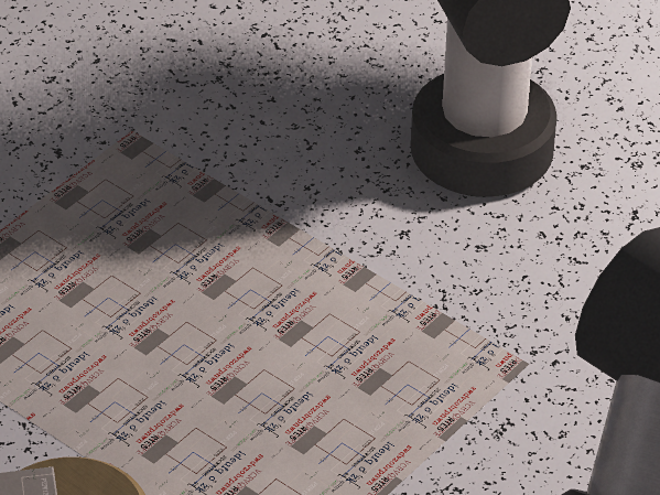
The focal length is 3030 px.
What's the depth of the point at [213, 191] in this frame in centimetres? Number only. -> 177
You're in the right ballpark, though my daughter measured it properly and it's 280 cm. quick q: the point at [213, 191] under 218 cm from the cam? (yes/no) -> no
